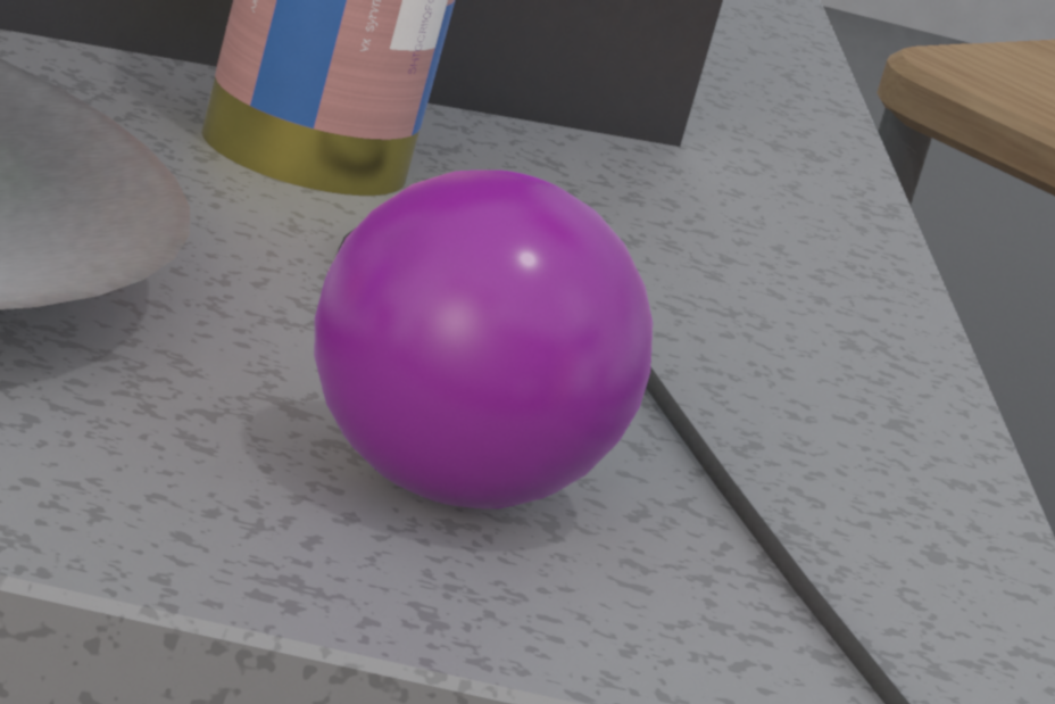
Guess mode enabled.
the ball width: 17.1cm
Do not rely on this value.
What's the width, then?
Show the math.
Distance: about 73.1 cm
Opposite edges: (363, 458), (601, 220)
Size in pixels = sqrt((601 - 363)^2 + (458 - 220)^2) = 337 px
Focal length: about 3770 px
Actual size = distance * size in pixels / focal length = 73.1 * 337 / 3770 = 6.5 cm
